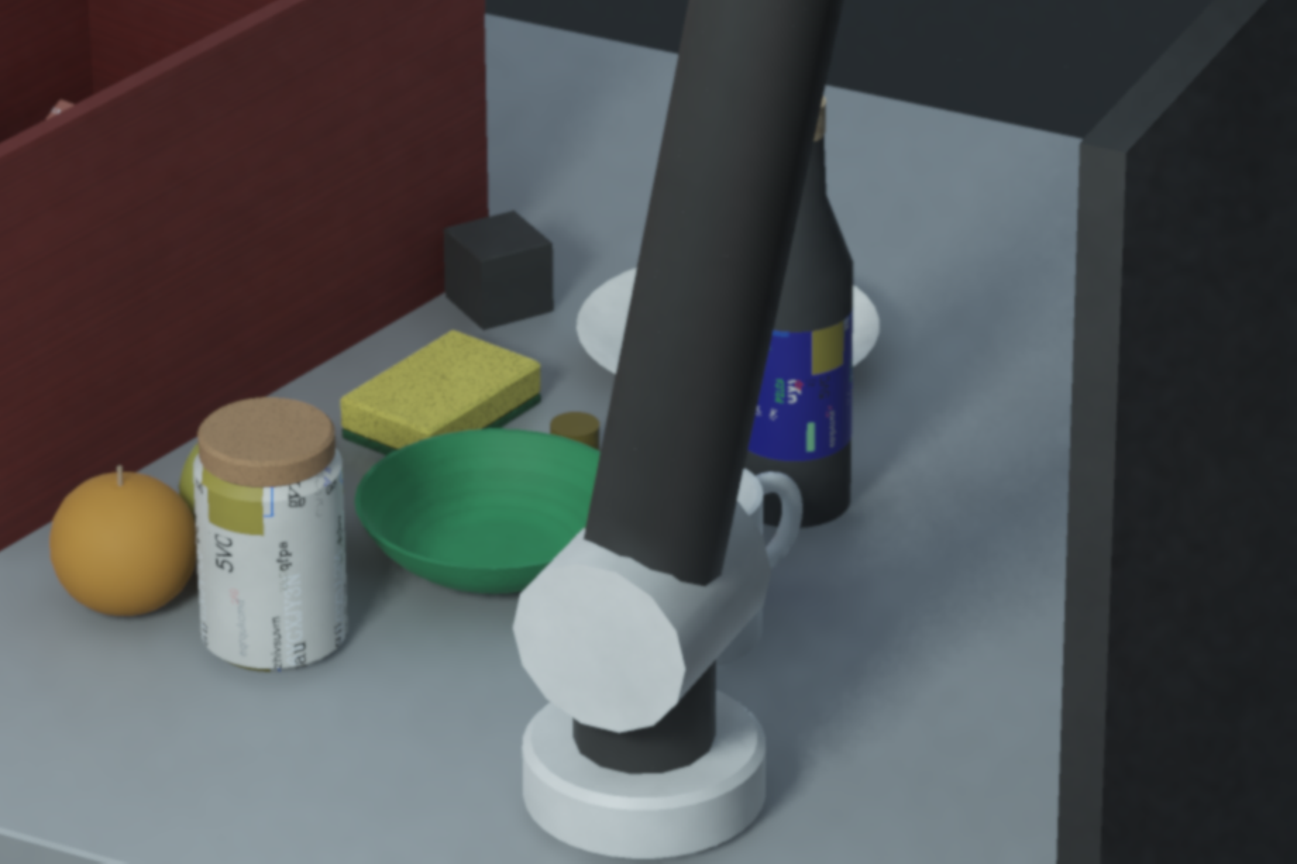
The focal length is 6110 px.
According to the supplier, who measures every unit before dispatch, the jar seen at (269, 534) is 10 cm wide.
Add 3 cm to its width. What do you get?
13 cm

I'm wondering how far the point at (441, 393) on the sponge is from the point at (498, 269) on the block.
17 cm

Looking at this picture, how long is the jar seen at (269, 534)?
19 cm

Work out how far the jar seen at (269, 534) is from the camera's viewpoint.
414 cm

